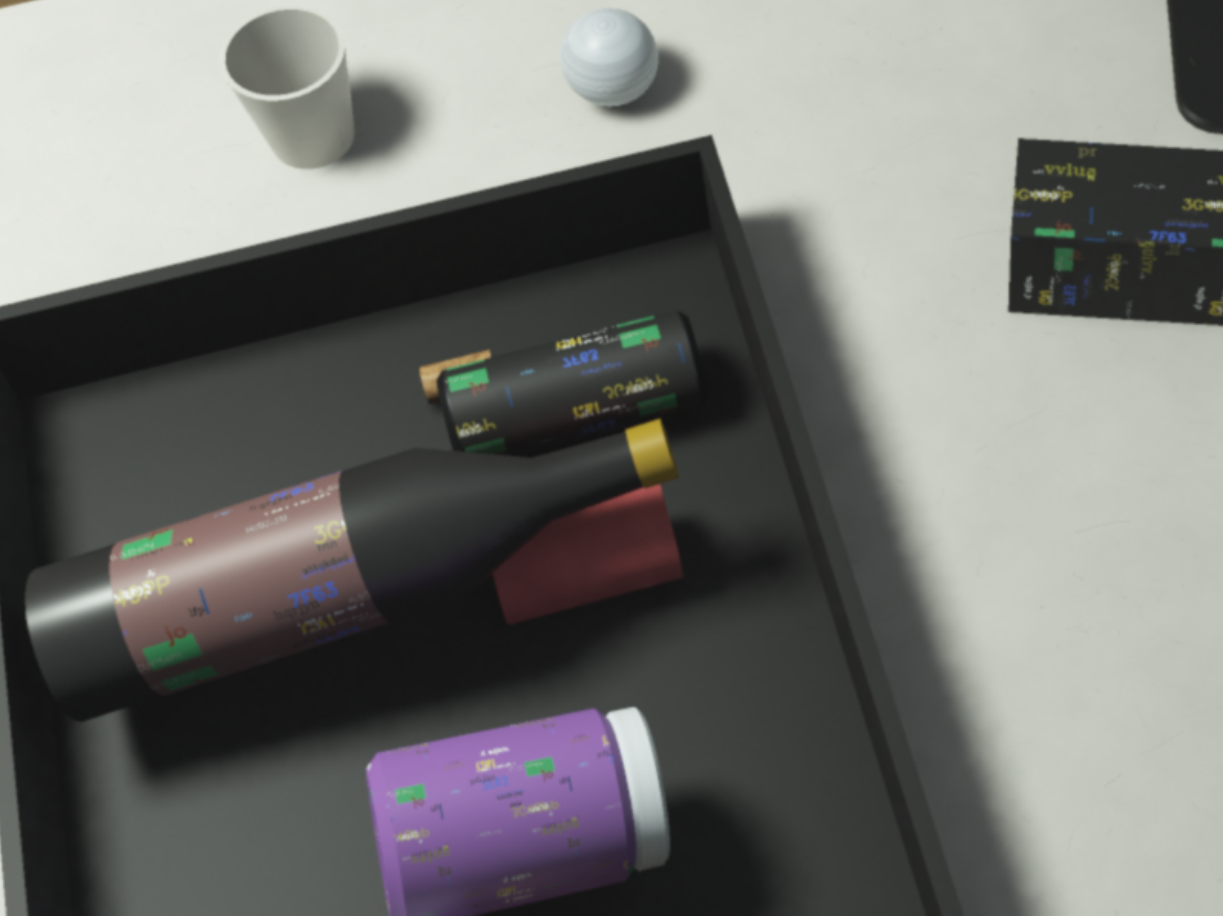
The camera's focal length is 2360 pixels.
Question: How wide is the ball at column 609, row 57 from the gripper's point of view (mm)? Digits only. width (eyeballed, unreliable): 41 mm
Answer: 55

